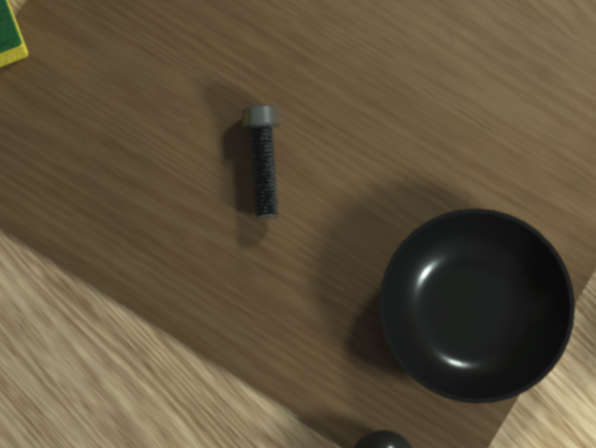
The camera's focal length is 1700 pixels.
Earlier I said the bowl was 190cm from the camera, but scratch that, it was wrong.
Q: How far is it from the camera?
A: 111.8cm.
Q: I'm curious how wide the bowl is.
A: 12.5cm.
